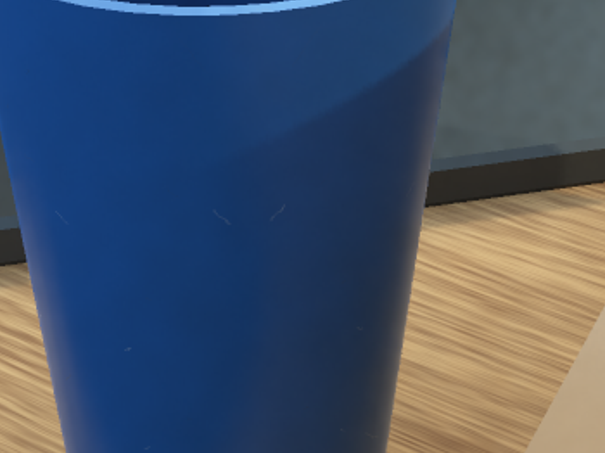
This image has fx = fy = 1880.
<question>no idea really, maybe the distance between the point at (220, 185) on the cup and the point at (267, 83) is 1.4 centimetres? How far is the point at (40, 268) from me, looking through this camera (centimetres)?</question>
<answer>about 28.6 centimetres</answer>
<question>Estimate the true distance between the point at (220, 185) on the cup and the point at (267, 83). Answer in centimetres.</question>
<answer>about 1.7 centimetres</answer>
